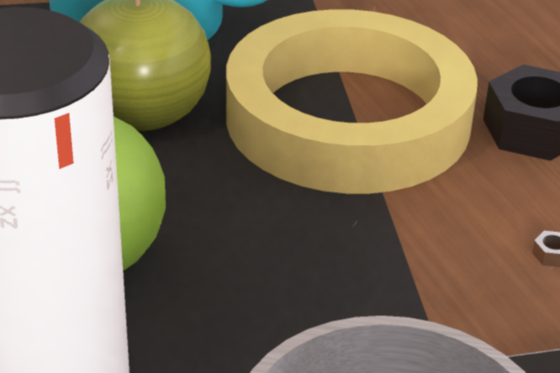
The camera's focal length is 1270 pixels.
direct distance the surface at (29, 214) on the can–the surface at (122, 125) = 4.4 inches
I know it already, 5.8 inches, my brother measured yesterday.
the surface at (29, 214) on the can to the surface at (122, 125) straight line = 5.8 inches
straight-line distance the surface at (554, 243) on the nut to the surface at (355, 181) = 4.2 inches
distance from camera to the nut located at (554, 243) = 25.2 inches
